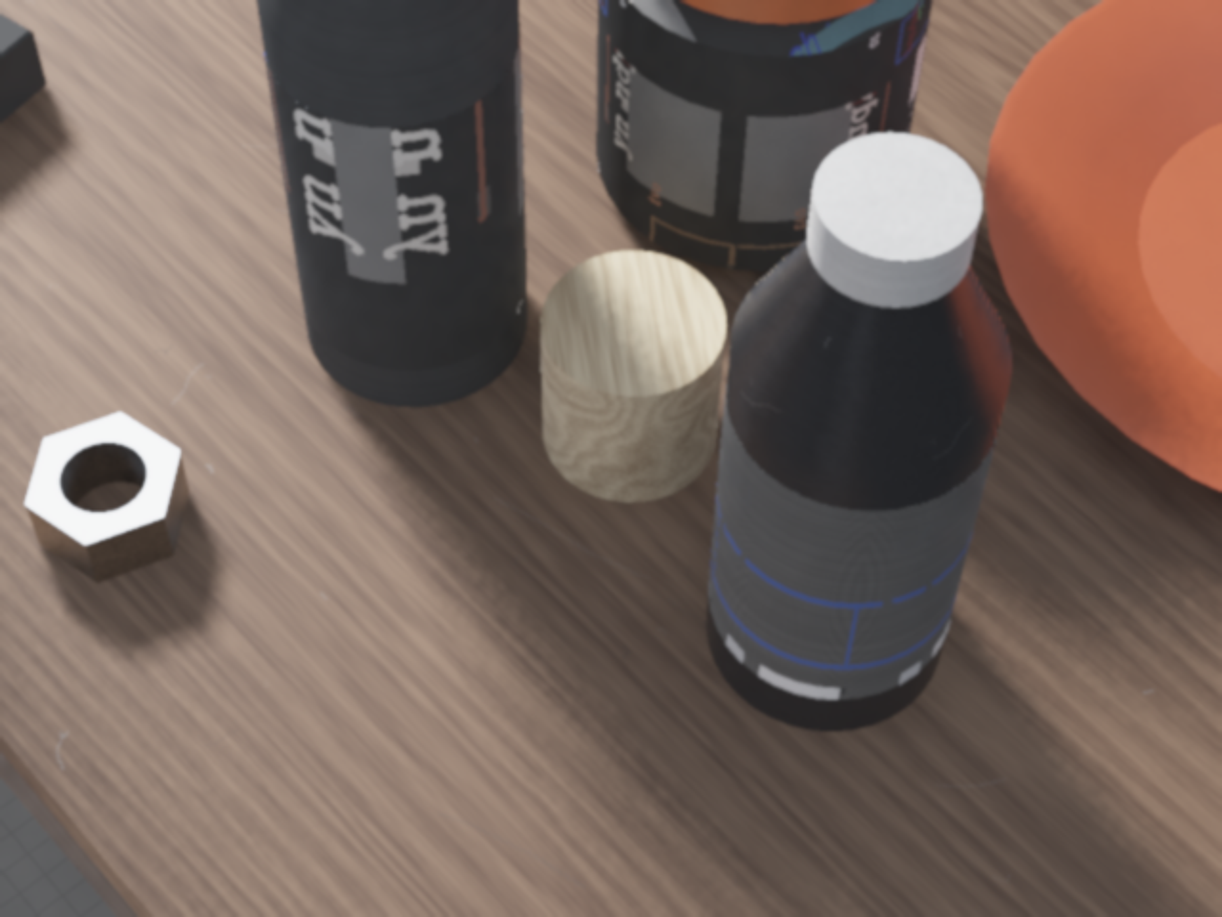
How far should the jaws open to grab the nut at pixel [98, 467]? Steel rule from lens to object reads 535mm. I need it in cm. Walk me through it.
Distance ≈ 53.5 cm, as given
Edge pixels: (32, 524), (183, 471)
Apparent span = sqrt((183 - 32)^2 + (524 - 471)^2) = 160 px
Focal length ≈ 2320 px
Actual span = distance * apparent span / focal length = 53.5 * 160 / 2320 = 3.7 cm
